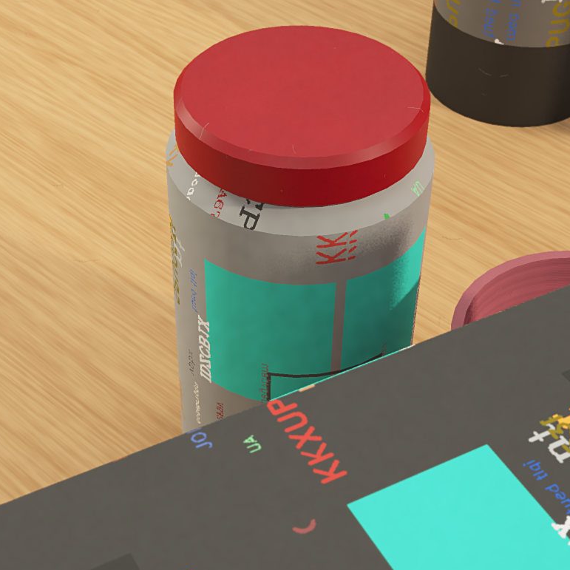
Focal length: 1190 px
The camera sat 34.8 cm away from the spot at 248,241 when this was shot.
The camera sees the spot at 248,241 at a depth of 34.8 cm.
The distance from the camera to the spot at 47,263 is 53.3 cm.
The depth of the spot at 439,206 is 56.9 cm.
